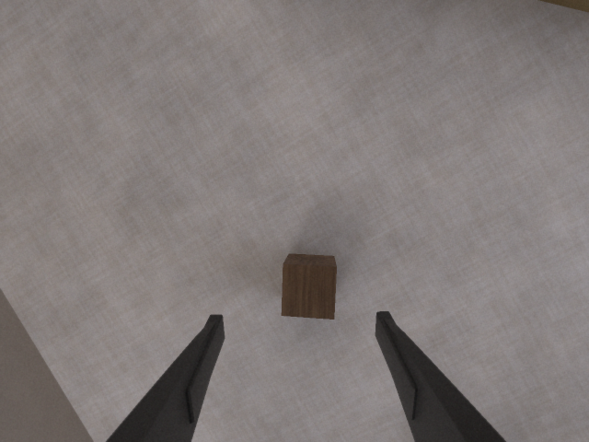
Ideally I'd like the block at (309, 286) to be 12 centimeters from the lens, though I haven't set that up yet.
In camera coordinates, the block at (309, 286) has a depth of 14 centimeters.
